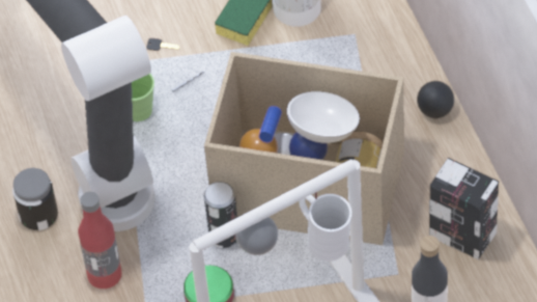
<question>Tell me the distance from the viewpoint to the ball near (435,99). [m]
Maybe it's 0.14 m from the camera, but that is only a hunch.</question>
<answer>4.35</answer>
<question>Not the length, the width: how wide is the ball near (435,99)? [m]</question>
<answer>0.06</answer>
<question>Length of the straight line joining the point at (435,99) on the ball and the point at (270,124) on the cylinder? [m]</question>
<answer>0.33</answer>
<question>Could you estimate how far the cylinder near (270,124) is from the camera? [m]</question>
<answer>4.19</answer>
